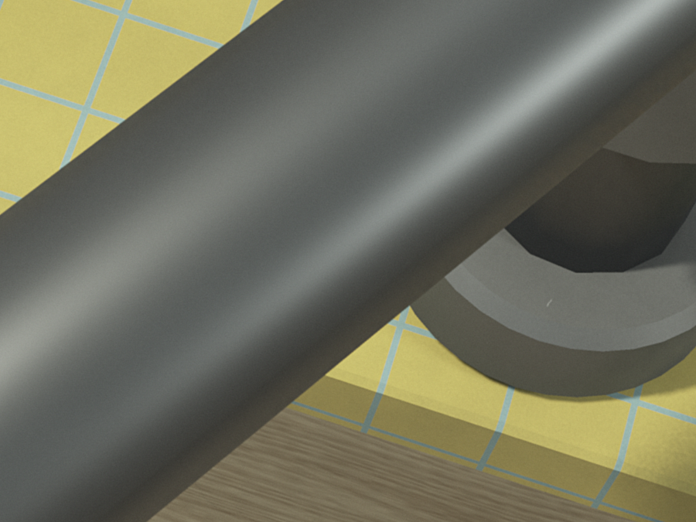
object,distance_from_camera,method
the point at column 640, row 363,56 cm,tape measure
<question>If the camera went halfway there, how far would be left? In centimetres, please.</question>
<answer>28 cm</answer>
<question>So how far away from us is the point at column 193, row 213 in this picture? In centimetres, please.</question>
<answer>35 cm</answer>
